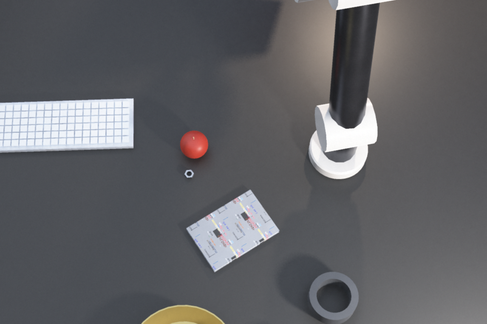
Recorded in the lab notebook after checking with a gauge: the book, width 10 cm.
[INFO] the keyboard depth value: 173 cm
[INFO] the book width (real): 10 cm
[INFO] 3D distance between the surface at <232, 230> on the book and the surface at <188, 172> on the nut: 15 cm
